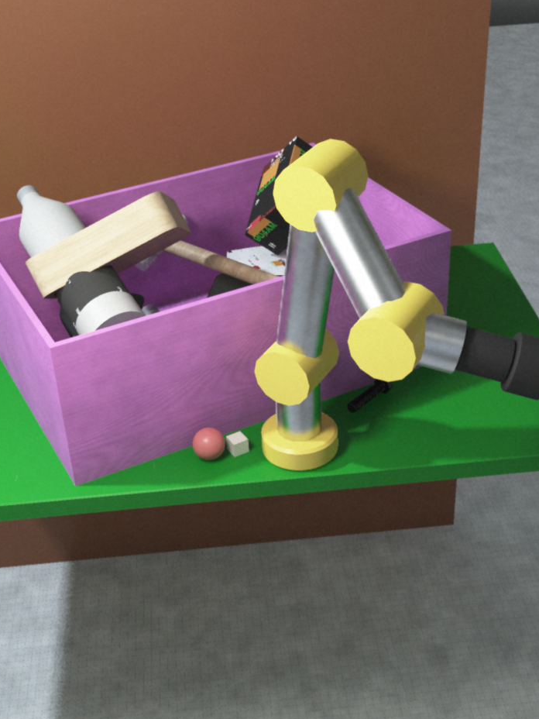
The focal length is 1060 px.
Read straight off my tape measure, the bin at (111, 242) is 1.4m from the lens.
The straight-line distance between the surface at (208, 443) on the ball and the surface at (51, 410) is 0.2m.
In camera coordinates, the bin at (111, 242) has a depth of 1.4m.
